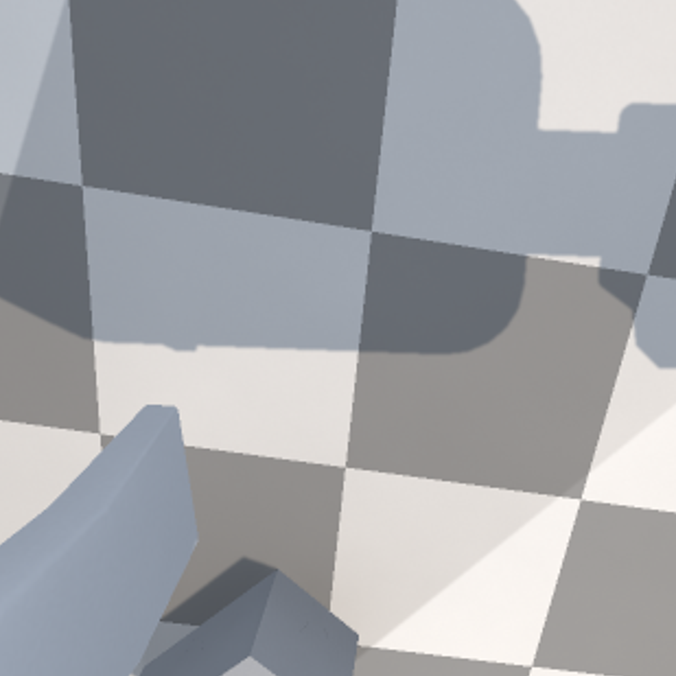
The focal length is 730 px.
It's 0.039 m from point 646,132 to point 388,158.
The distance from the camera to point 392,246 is 0.118 m.
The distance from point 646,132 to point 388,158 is 0.039 m.
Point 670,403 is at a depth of 0.122 m.
